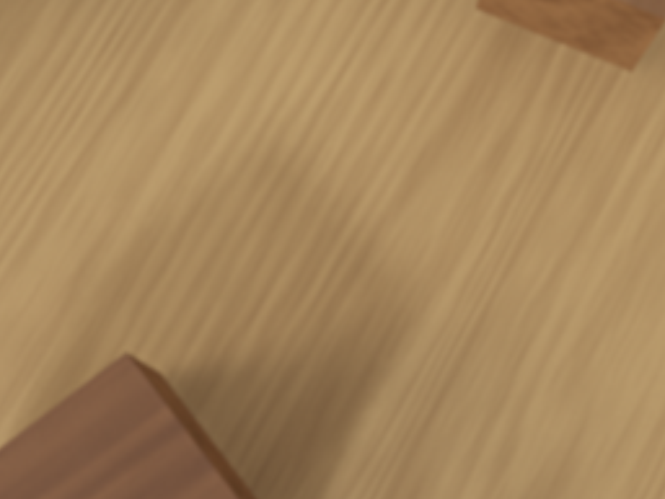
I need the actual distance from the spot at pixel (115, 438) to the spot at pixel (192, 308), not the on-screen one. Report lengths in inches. 1.6 inches.
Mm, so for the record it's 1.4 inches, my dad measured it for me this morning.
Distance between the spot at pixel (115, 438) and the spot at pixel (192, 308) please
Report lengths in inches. 1.4 inches.
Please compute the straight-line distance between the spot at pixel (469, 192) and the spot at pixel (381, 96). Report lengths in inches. 0.7 inches.
